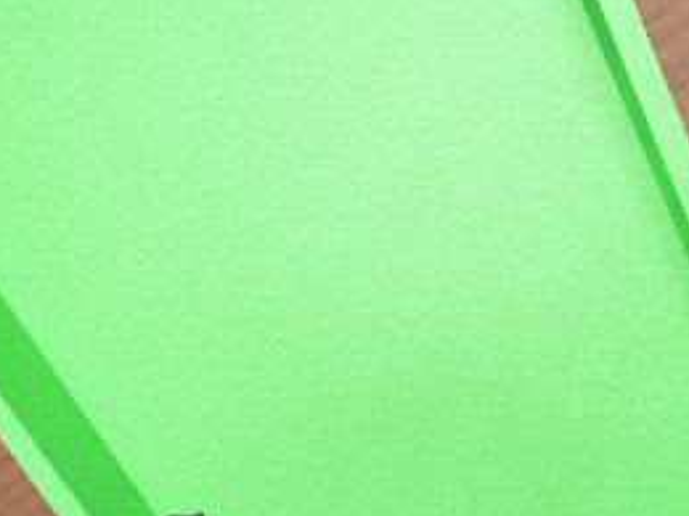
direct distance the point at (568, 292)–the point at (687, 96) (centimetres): 6.4
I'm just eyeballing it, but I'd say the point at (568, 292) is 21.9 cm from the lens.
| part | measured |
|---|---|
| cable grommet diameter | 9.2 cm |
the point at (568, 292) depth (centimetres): 22
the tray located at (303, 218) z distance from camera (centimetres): 22.9
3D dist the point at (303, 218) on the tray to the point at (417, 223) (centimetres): 3.2
